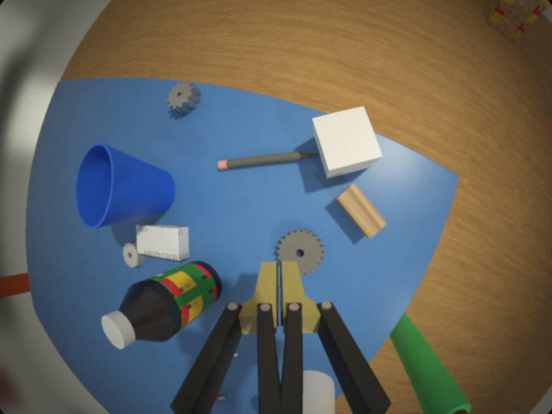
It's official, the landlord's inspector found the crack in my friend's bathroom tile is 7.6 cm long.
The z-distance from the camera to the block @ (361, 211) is 19.1 cm.
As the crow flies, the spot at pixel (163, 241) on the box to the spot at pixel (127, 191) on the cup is 9 cm.
